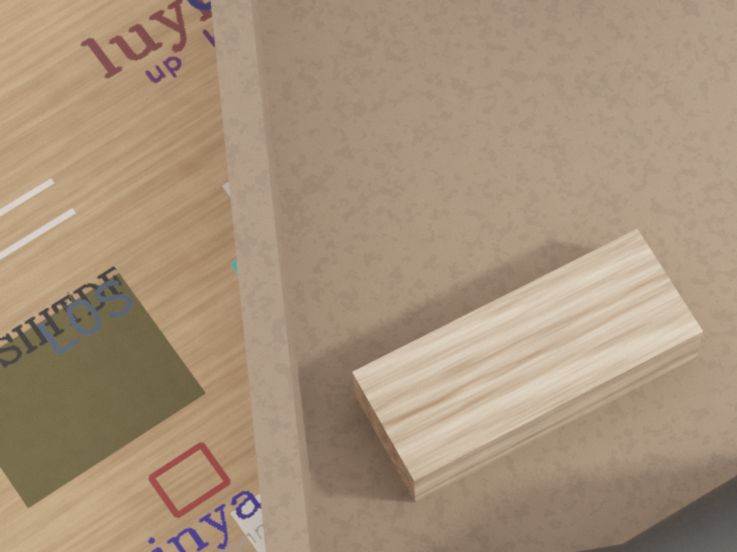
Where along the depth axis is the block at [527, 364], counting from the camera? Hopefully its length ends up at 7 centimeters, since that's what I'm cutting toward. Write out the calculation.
Actual size: about 10.0 cm
Edge pixels: (379, 439), (674, 286)
Apparent size = sqrt((674 - 379)^2 + (439 - 286)^2) = 332 px
Focal length: about 2240 px
Distance = focal length * actual size / apparent size = 2240 * 10.0 / 332 = 67.5 cm
